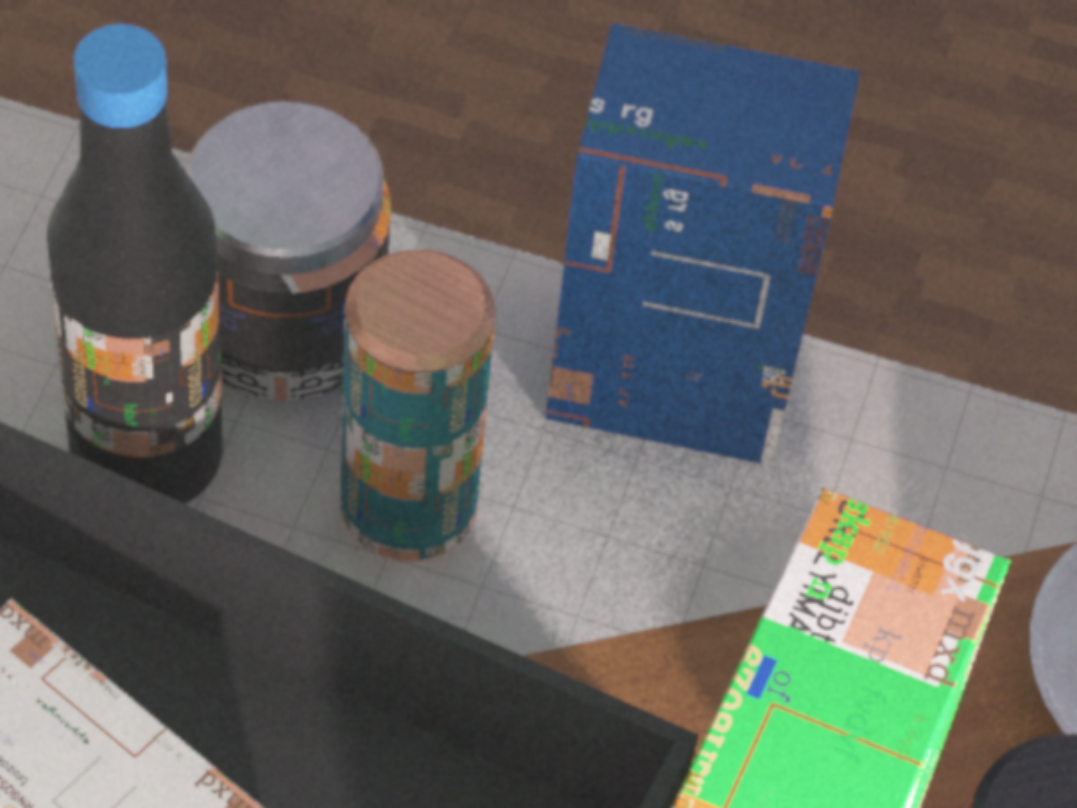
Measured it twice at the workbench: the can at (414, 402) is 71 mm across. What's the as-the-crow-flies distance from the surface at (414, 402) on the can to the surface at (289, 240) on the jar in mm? 130
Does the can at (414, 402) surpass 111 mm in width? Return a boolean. False
